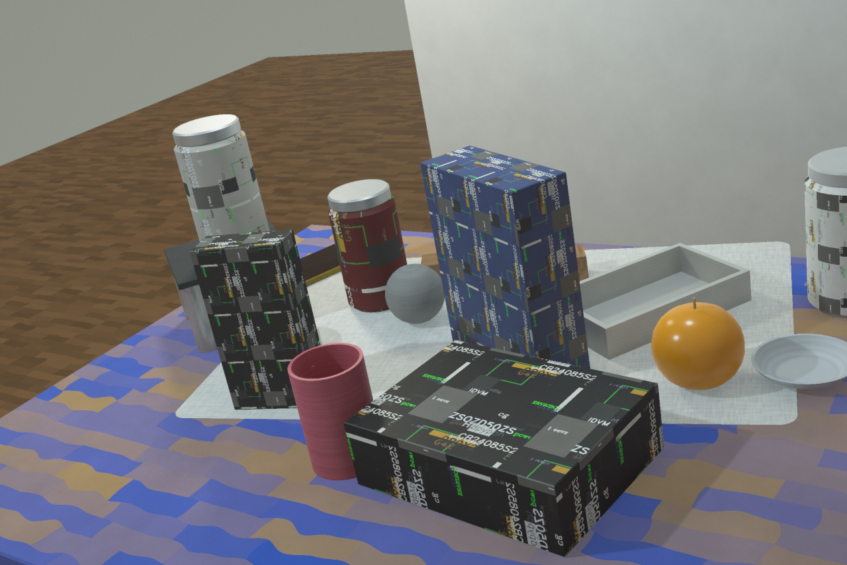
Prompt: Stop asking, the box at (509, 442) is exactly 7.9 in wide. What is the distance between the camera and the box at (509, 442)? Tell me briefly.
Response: It's 26.2 in away.

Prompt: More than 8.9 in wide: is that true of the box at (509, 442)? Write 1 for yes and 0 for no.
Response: 0

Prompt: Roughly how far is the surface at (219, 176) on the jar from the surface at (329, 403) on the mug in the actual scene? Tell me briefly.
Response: 12.4 in

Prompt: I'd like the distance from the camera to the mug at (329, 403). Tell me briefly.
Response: The camera is 28.8 in from the mug at (329, 403).

